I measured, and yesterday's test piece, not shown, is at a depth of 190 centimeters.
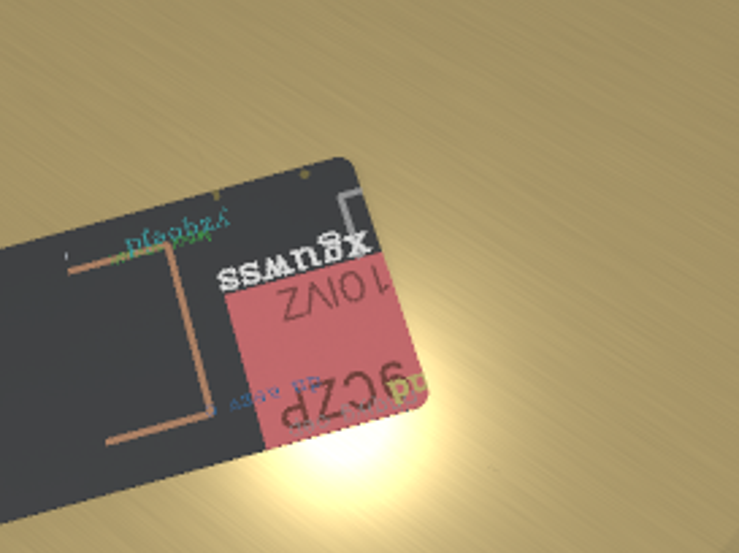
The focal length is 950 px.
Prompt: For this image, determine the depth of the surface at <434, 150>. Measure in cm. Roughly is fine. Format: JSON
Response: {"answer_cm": 20}

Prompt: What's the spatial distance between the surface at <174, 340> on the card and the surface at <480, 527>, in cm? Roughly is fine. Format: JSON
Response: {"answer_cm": 7}

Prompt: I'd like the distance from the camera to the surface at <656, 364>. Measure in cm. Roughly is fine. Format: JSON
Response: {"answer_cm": 18}

